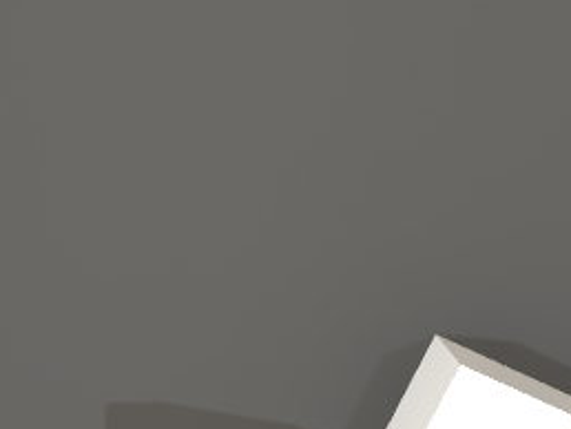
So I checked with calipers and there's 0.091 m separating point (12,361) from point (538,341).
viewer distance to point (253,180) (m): 0.168
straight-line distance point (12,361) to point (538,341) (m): 0.091
